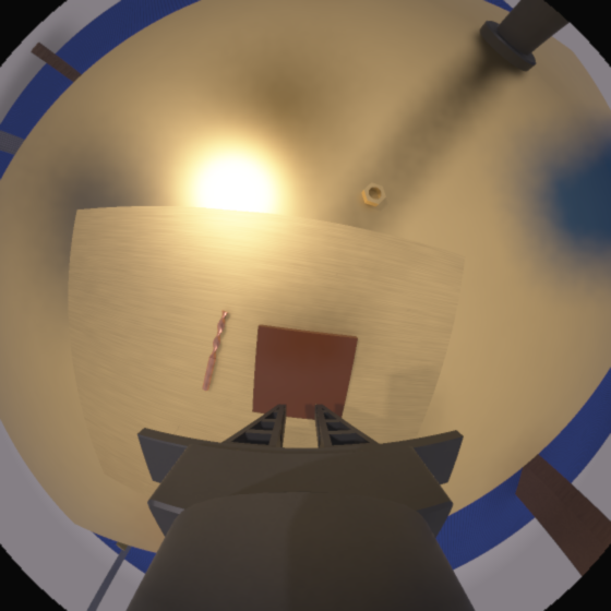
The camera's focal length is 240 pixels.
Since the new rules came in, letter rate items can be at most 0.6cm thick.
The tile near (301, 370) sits 14.6cm from the camera.
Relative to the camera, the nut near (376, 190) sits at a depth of 13.6cm.
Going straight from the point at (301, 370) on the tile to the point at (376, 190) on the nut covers 12.3cm.
